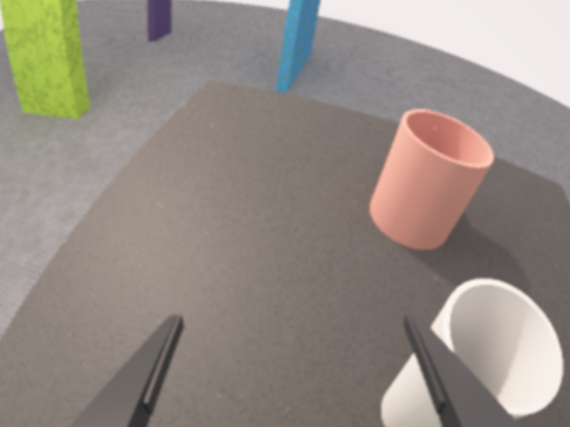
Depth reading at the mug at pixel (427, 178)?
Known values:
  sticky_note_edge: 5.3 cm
29 cm
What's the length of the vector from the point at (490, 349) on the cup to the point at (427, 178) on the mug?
15 cm
